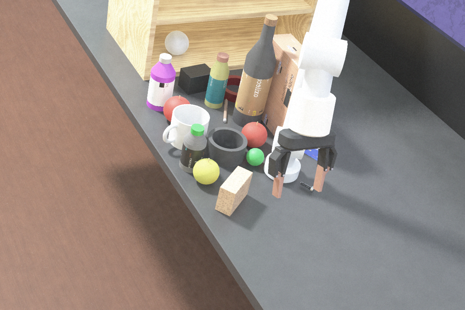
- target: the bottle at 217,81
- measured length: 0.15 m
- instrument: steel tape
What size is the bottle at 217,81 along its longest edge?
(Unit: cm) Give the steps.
Physical size = 15.0 cm, as given
There's nothing to calculate: the length is 15.0 cm.
